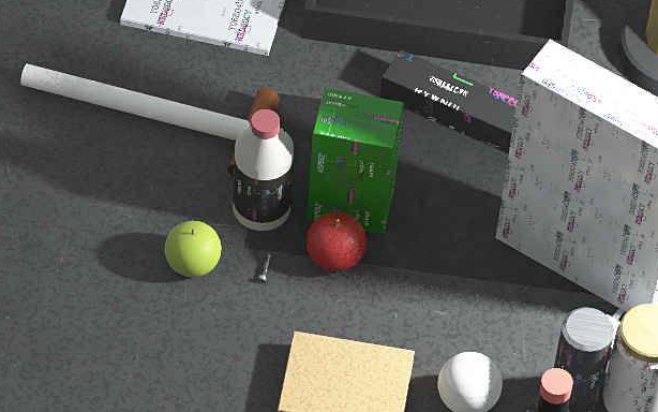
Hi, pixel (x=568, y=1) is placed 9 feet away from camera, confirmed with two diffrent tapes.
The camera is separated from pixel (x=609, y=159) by 8 feet.
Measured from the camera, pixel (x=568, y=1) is 9 feet away.
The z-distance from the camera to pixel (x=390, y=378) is 8 feet.
